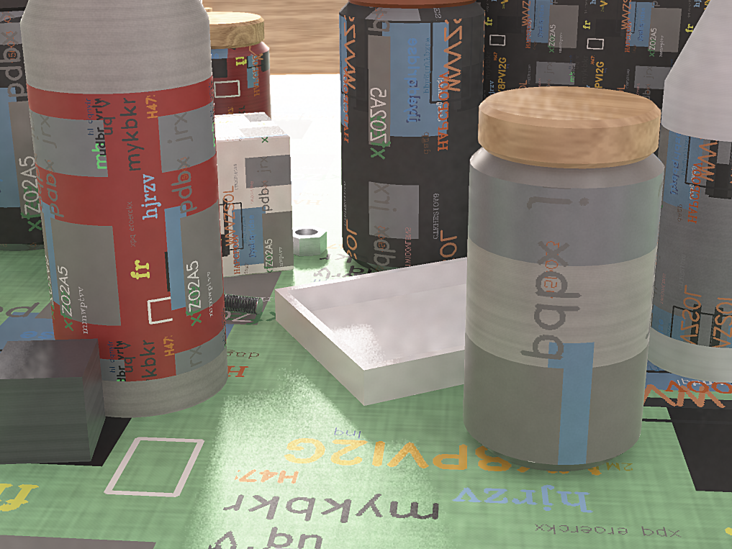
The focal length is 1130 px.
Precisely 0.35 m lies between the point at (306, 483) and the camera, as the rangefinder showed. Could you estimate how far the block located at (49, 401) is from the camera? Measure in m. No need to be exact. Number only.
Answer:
0.36
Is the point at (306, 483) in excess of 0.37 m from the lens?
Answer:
No.
